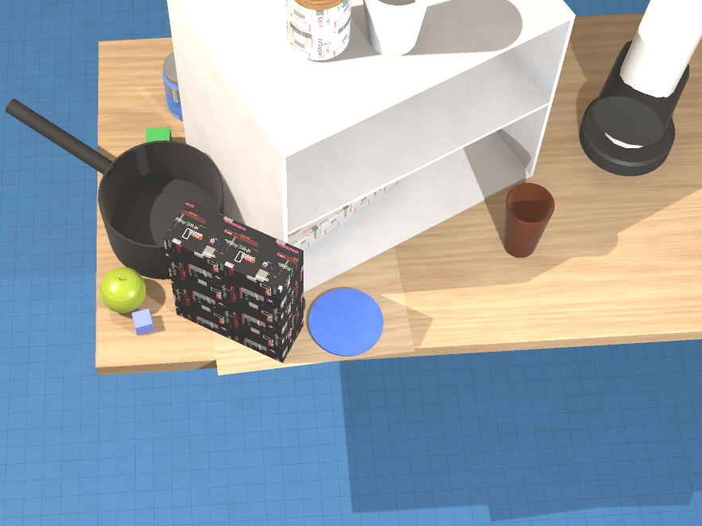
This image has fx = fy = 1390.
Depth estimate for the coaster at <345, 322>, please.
About 189 centimetres.
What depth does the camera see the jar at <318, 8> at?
About 156 centimetres.
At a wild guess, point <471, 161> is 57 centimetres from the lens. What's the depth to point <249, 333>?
About 183 centimetres.
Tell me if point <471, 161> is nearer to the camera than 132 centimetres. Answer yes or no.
No.
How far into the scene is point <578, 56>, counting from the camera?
About 212 centimetres.
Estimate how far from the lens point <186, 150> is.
About 192 centimetres.
